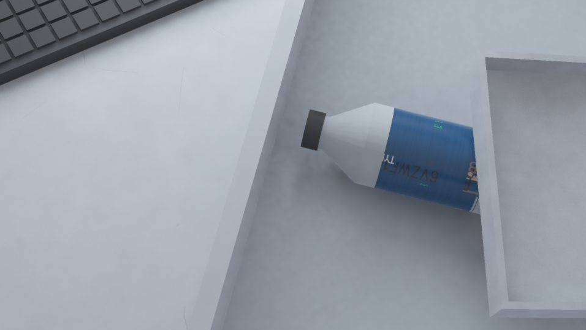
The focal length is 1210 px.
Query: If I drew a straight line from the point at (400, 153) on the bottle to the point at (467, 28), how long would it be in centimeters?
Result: ~18.8cm
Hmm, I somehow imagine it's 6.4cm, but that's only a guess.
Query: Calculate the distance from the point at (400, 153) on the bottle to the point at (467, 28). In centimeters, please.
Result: ~18.8cm
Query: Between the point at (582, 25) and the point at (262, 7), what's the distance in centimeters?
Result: ~28.1cm
